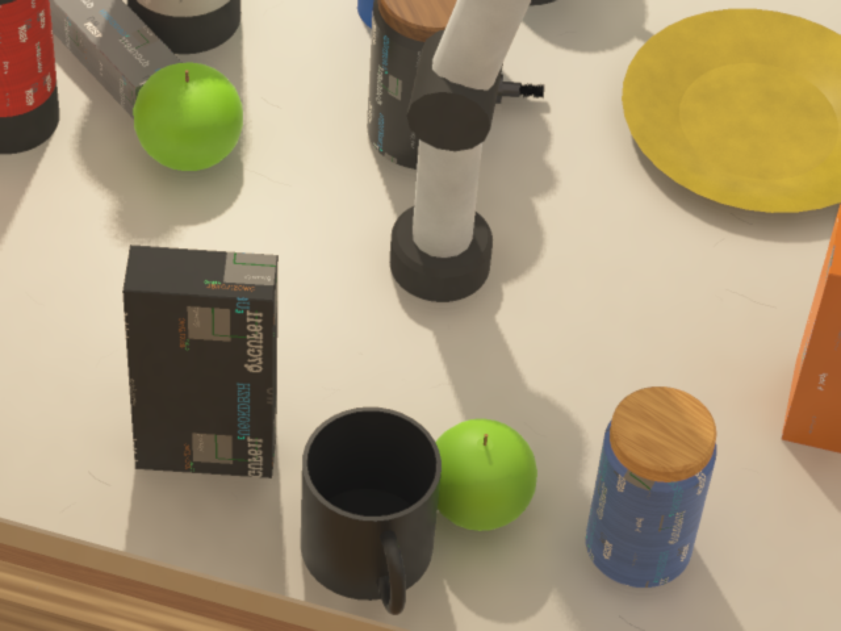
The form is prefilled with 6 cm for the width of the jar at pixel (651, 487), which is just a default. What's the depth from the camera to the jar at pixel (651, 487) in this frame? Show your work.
Actual size ≈ 6.8 cm
Edge pixels: (597, 476), (705, 497)
Size in pixels = √((705 − 597)² + (497 − 476)²) = 110 px
Focal length ≈ 2400 px
Distance = focal length × actual size ÷ size in pixels = 2400 × 6.8 ÷ 110 = 148.4 cm
